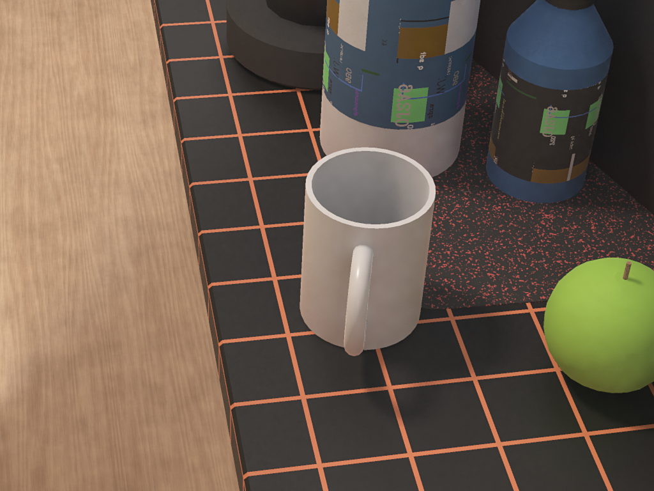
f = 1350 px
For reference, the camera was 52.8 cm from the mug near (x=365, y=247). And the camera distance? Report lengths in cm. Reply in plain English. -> You said it's 52.8 centimetres.
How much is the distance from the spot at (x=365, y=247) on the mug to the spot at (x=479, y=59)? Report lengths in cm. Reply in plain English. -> It comes to 24.2 centimetres.
